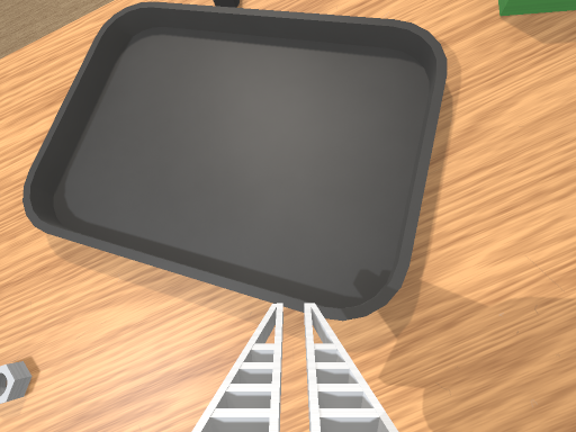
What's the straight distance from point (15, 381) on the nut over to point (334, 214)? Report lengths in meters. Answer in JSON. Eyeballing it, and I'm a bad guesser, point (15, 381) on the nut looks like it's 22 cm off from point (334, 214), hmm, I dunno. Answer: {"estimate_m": 0.198}
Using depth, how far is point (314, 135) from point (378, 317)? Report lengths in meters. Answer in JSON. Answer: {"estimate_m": 0.108}
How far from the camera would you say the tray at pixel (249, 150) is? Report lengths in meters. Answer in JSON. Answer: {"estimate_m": 0.192}
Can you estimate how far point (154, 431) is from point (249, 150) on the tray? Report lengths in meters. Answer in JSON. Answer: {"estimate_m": 0.161}
